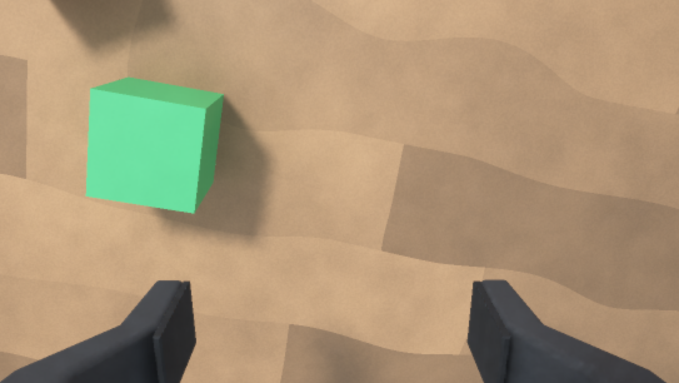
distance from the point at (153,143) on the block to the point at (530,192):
0.145 metres
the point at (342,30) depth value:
0.189 metres
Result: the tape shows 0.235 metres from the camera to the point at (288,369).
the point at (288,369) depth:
0.235 metres
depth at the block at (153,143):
0.165 metres
